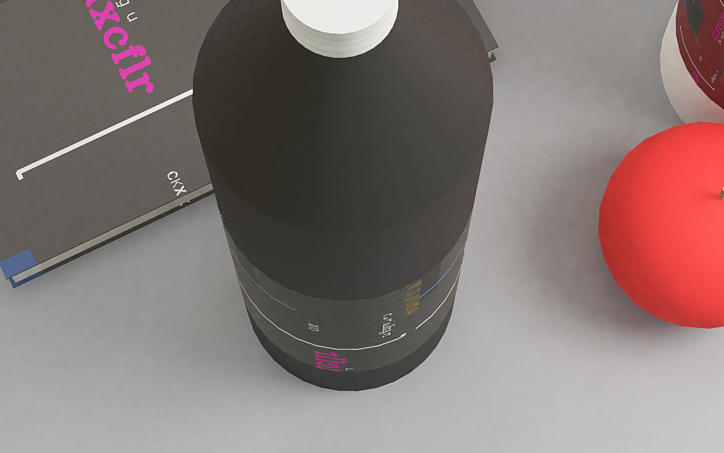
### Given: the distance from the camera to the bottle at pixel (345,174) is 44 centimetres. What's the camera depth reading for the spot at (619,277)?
63.3 centimetres

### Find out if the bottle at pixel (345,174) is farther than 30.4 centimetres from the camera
Yes

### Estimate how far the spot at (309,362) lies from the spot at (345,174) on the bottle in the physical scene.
19.2 centimetres

